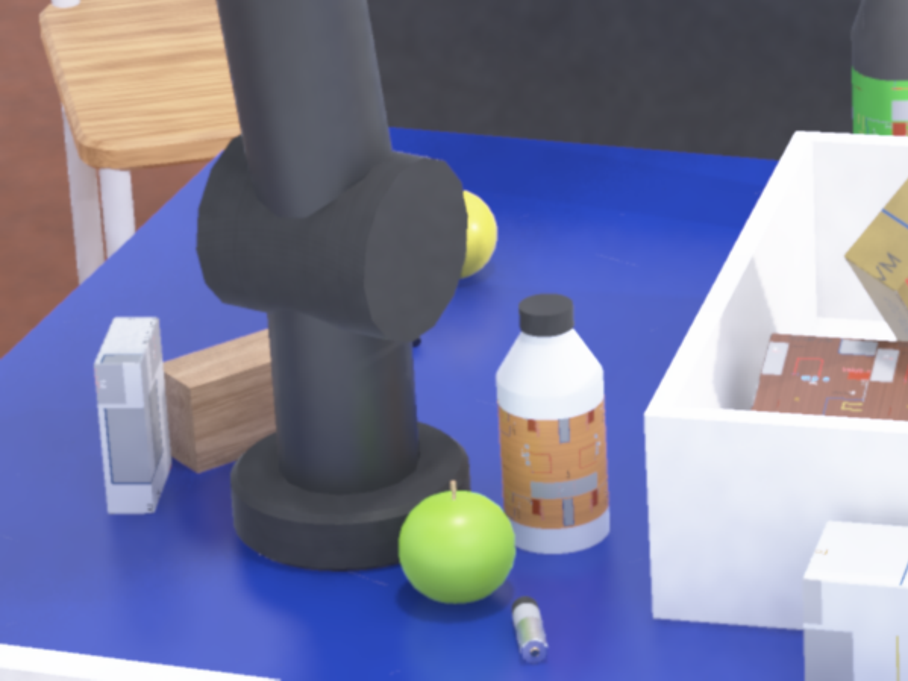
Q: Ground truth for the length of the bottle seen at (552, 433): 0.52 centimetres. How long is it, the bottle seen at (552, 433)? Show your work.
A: 0.52 centimetres can't be right, so I'll go by the picture.
Distance from the camera ≈ 241.2 cm
Endpoints: (545, 293), (558, 552)
Size in the image = sqrt((558 - 545)^2 + (552 - 293)^2) = 259 px
Focal length ≈ 4400 px
Actual size = distance from the camera * size in the image / focal length = 241.2 * 259 / 4400 = 14.2 cm
